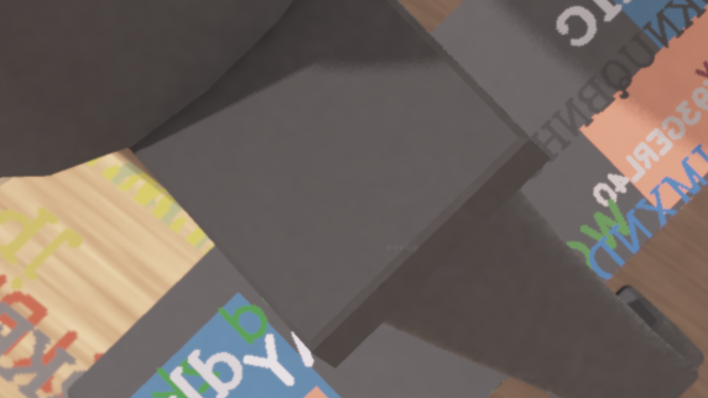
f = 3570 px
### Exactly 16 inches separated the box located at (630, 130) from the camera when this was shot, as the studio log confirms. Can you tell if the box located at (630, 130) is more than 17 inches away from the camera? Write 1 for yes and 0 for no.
0

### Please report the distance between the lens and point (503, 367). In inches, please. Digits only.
14.2

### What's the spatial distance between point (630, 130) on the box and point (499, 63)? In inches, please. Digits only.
0.7

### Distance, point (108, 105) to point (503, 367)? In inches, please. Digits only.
2.7

